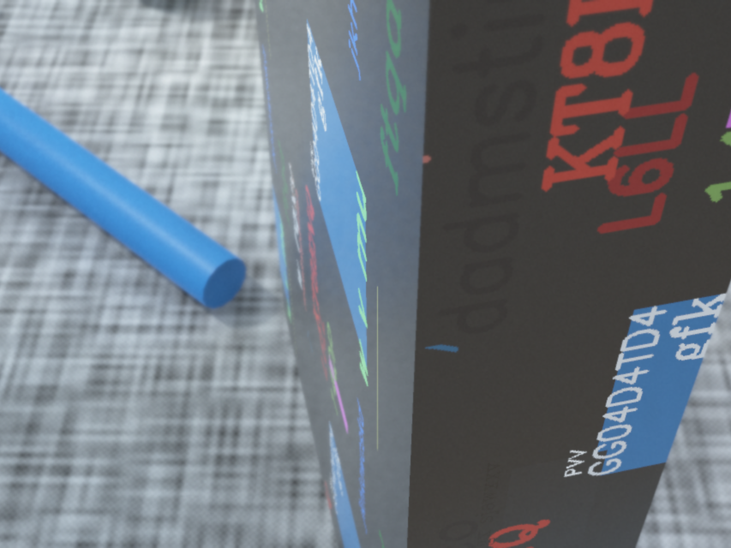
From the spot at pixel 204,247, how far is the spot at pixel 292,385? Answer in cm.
7.1 centimeters

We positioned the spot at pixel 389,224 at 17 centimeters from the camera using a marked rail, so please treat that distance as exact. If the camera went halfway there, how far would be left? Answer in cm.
8.5 centimeters

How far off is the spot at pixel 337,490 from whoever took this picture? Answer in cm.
35 centimeters

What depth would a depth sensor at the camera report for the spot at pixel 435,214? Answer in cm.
14.5 centimeters

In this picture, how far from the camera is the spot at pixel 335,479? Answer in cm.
35 centimeters

